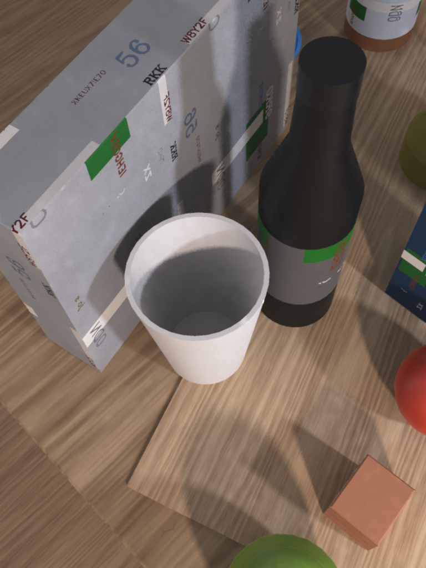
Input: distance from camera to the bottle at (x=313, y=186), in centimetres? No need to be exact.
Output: Roughly 33 cm.
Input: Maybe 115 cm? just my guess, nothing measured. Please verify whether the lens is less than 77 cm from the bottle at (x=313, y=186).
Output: Yes
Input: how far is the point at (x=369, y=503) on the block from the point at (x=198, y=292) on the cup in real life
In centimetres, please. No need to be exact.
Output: approx 18 cm
